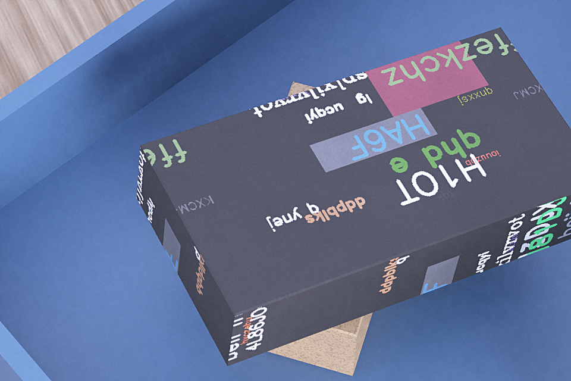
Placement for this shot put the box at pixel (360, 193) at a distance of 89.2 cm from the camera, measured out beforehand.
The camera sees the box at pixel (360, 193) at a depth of 89.2 cm.
